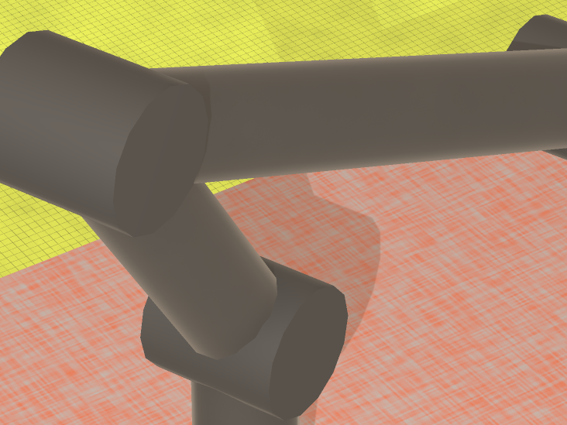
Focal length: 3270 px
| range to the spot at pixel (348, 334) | 1.91 m |
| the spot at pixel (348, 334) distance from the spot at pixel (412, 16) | 1.87 m |
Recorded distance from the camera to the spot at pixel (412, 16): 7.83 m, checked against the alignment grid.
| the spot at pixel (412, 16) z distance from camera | 7.83 m |
